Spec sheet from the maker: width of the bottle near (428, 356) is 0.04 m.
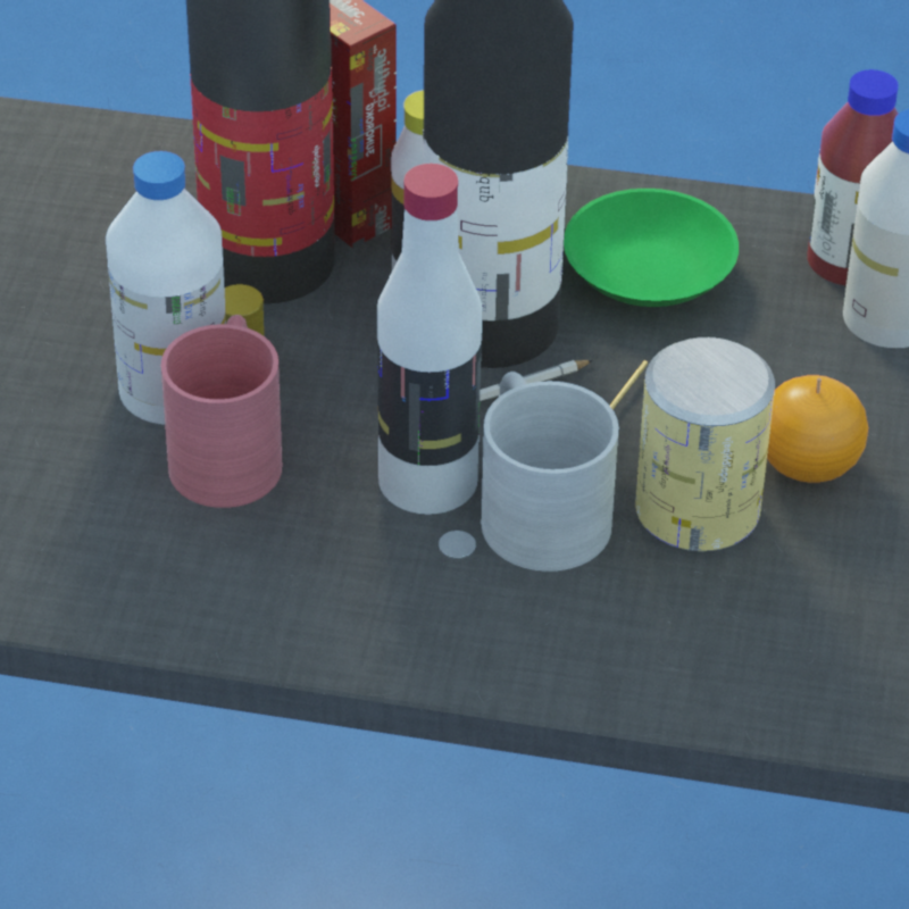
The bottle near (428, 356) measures 0.04 m across.
